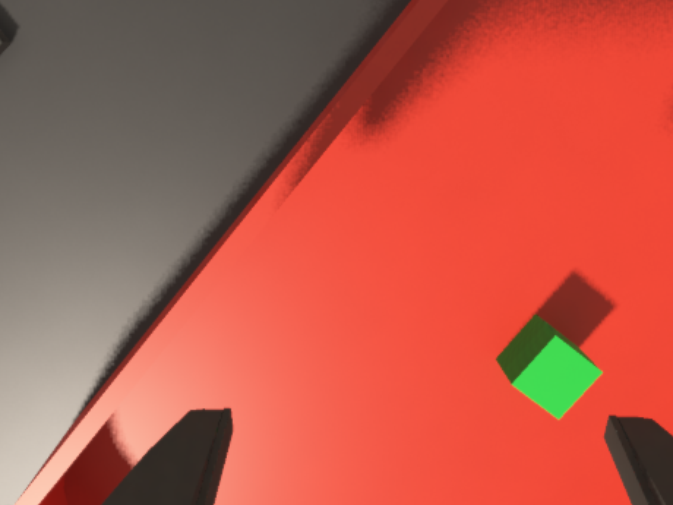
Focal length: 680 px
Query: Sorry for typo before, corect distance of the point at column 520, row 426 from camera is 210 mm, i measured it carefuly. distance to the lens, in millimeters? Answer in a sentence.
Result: The stated value is 210 mm.
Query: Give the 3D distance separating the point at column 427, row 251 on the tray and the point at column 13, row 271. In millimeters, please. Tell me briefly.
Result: 118 mm
